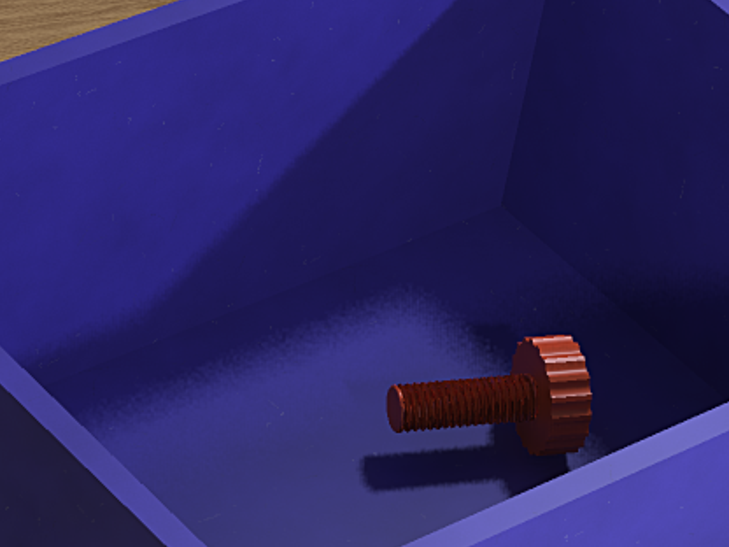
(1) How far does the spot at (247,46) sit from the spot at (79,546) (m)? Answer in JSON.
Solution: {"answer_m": 0.3}
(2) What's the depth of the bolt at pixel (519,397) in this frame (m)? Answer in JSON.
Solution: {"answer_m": 1.94}
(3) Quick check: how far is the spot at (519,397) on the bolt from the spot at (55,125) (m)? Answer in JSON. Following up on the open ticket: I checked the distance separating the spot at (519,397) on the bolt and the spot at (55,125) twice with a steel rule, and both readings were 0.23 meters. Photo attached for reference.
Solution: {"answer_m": 0.23}
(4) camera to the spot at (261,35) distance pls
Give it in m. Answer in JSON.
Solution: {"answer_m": 1.94}
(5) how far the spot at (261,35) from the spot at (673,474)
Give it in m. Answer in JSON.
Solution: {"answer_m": 0.3}
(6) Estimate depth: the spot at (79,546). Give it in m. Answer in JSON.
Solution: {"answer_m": 1.71}
